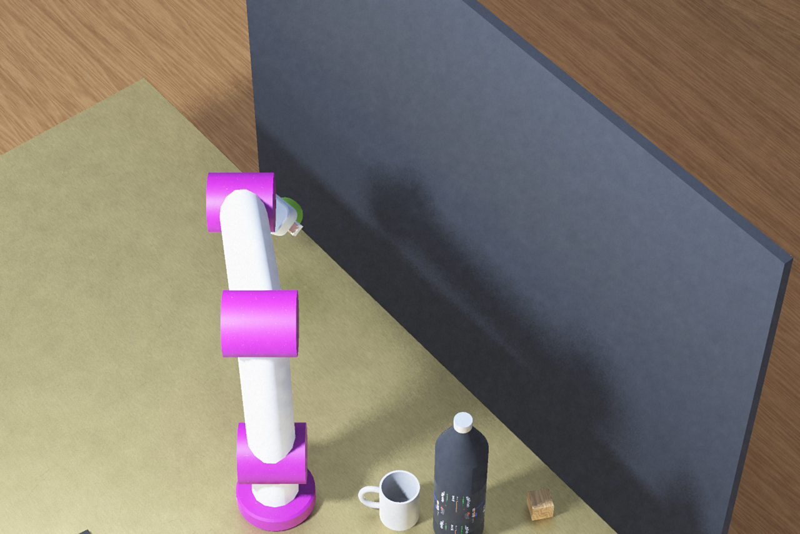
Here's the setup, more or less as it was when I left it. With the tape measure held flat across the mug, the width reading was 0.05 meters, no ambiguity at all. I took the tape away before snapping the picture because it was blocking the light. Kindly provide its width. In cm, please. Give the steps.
Real size = 5.0 cm (from the question)
So the width is 5.0 cm.
